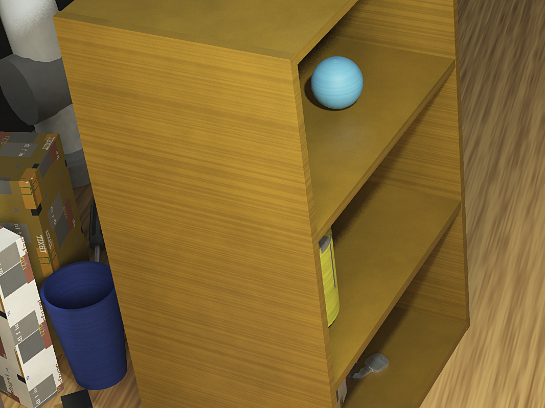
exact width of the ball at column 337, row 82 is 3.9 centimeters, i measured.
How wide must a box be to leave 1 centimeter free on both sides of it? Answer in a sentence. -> That comes to 5.9 centimeters.
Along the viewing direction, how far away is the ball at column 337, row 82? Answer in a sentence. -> The camera sees the ball at column 337, row 82 at a depth of 105.2 centimeters.
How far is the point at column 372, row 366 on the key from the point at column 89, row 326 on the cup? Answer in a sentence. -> The direct distance between the point at column 372, row 366 on the key and the point at column 89, row 326 on the cup works out to 24.9 centimeters.
